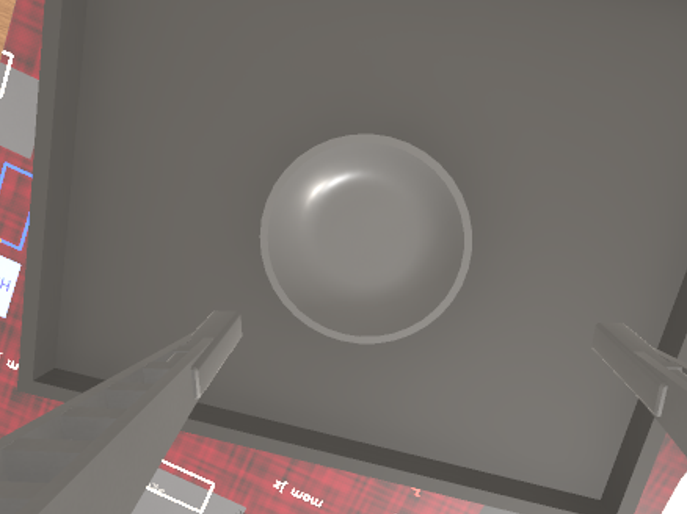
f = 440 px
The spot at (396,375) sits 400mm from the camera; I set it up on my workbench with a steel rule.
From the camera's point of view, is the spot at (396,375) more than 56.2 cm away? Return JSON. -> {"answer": false}
